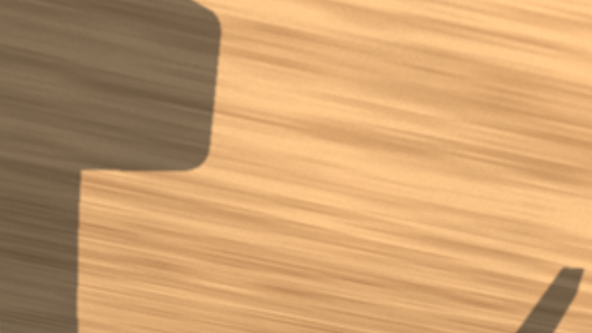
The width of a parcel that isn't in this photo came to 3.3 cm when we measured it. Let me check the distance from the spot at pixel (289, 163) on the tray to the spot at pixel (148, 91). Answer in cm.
About 2.9 cm.
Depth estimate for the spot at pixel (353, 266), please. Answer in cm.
About 16.4 cm from the camera.
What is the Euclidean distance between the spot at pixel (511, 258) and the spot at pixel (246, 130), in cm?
Just about 6 cm.
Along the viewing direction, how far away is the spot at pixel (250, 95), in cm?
14.1 cm.
